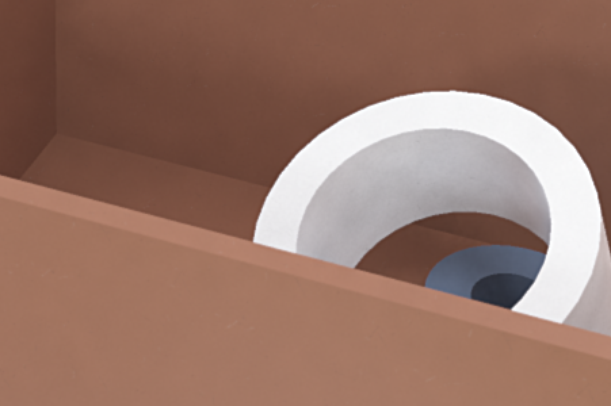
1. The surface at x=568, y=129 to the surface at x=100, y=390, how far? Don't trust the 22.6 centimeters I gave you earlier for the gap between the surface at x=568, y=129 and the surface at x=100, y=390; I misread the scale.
Around 27.1 centimeters, point to point.
